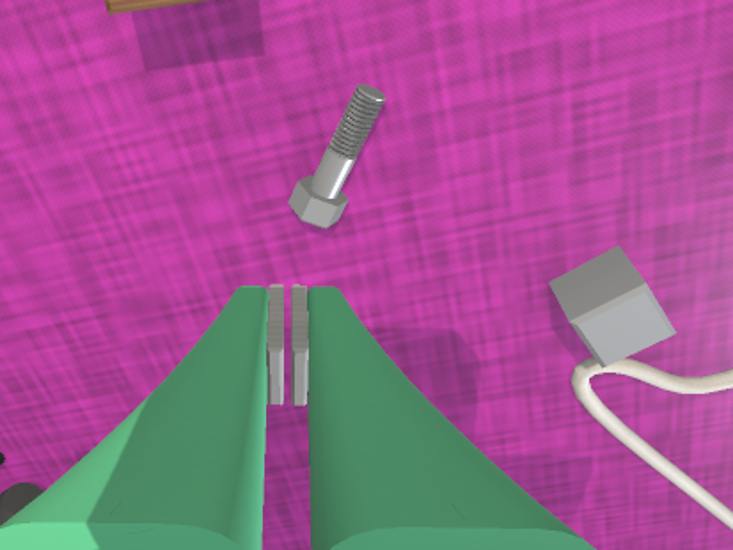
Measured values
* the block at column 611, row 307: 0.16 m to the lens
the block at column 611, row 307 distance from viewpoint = 0.16 m.
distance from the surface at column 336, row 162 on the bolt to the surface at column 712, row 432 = 0.14 m.
